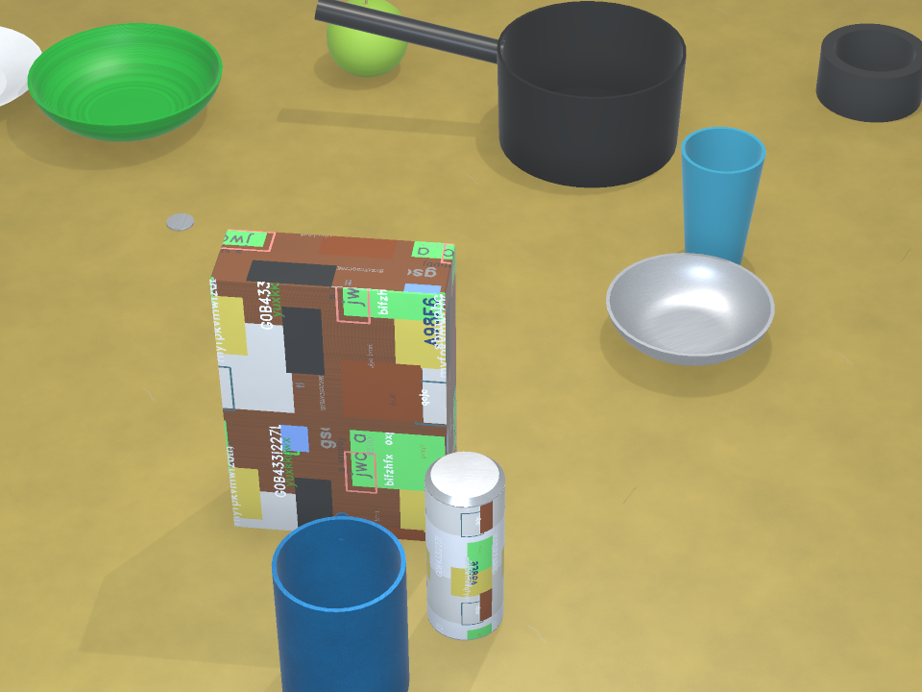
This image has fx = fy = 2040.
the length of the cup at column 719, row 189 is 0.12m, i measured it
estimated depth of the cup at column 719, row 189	1.86m
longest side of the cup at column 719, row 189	0.12m
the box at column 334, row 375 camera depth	1.56m
